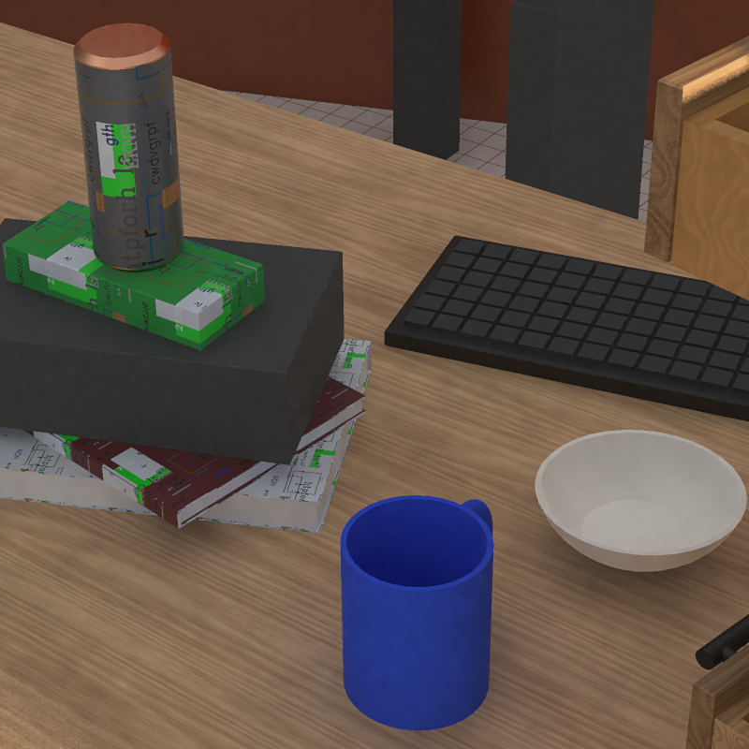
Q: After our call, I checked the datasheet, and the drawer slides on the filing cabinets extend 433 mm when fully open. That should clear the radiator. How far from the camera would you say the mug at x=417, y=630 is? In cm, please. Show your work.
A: Real span ≈ 11.6 cm
Edge pixels: (416, 495), (416, 729)
Apparent span = 729 − 495 = 234 px
Focal length ≈ 1960 px
Distance = focal length × real span ÷ apparent span = 1960 × 11.6 ÷ 234 = 97.2 cm
